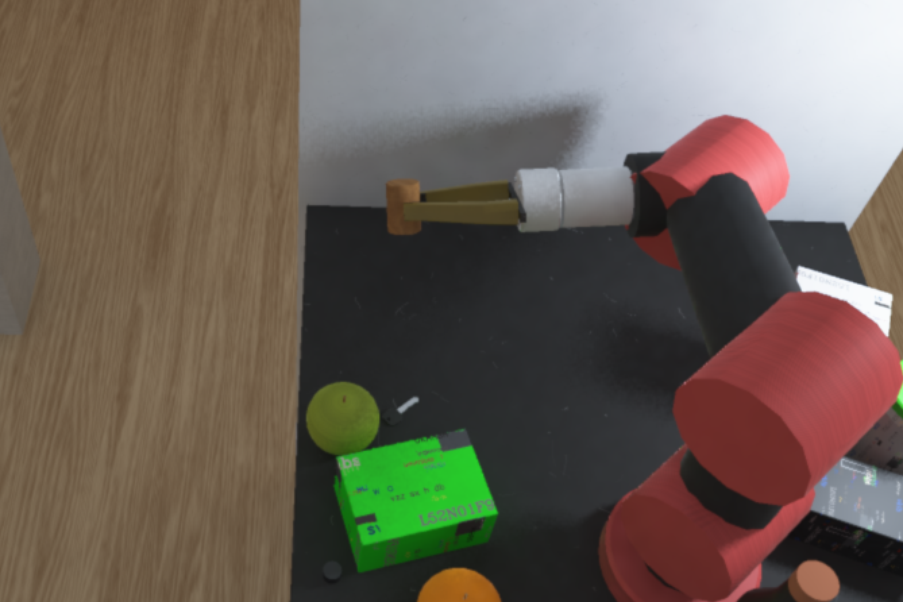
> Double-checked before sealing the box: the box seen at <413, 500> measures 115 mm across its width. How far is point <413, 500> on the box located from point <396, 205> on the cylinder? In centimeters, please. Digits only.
23.9
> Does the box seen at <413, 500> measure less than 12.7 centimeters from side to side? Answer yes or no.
yes
